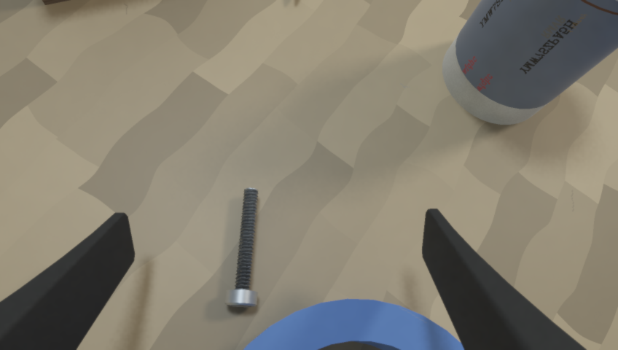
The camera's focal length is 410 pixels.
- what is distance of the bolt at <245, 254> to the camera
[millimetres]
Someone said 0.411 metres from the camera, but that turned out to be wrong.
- 153 millimetres
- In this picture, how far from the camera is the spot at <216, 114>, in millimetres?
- 183 millimetres
